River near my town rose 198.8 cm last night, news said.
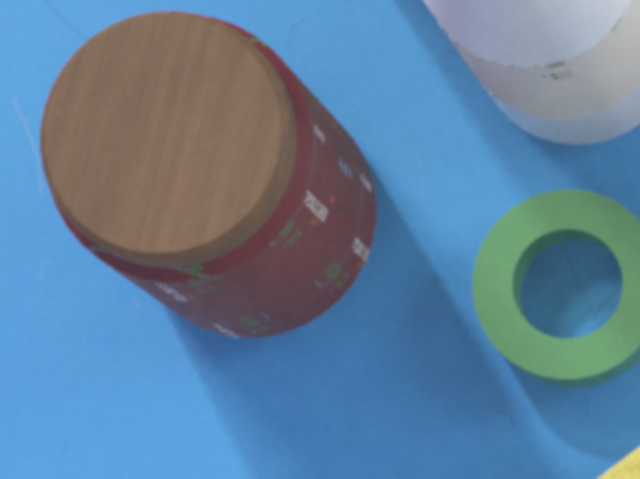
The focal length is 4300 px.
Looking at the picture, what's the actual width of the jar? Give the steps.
Depth ≈ 116.5 cm
Endpoints: (114, 269), (301, 82)
Size in the image = √((301 - 114)² + (269 - 82)²) = 264 px
Physical size = depth · size in the image / focal length = 116.5 · 264 / 4300 = 7.2 cm
